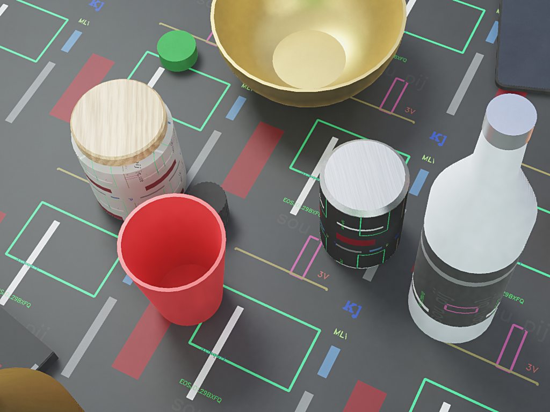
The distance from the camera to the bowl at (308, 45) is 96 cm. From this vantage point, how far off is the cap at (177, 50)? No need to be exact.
The depth is 95 cm.
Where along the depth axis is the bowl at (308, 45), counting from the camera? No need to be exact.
96 cm from the camera.
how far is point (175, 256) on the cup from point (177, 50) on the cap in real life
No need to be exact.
23 cm
